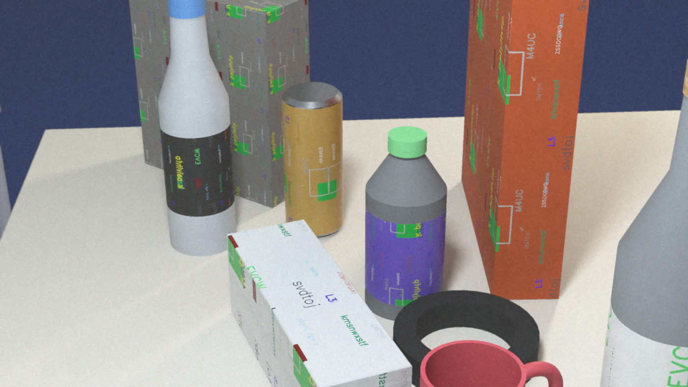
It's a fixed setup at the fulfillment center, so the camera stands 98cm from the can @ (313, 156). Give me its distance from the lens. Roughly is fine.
The camera is 98cm from the can @ (313, 156).
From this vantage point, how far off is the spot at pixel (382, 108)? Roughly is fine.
The camera is 297cm from the spot at pixel (382, 108).
